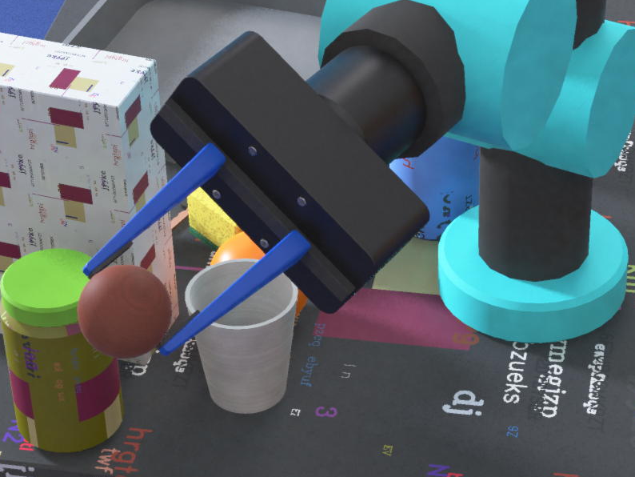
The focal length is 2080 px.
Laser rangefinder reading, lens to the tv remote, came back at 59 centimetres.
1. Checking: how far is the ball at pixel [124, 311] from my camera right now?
92.7 centimetres
